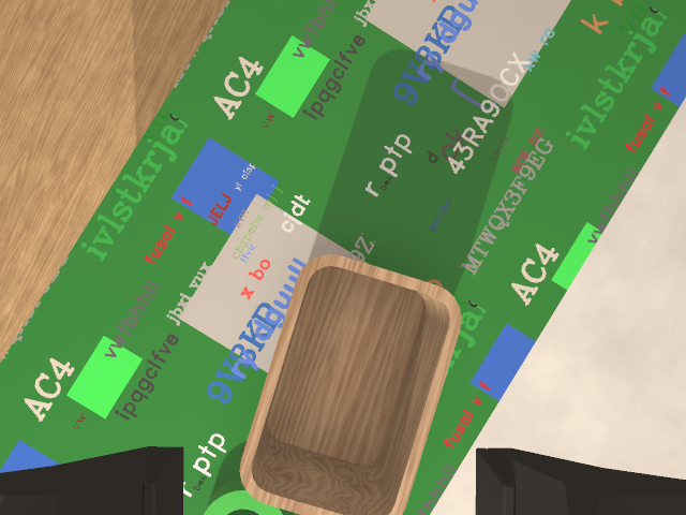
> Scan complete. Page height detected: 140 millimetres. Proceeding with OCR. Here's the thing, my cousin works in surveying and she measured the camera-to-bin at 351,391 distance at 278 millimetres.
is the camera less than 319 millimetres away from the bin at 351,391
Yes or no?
yes
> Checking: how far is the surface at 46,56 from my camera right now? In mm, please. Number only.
965
